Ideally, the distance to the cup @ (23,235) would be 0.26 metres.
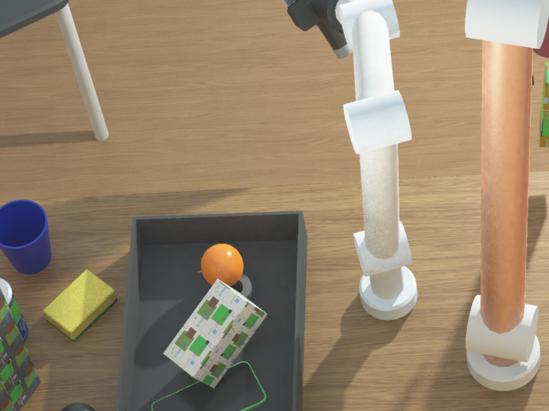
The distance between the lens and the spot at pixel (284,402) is 2.95 metres.
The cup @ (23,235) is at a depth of 3.15 metres.
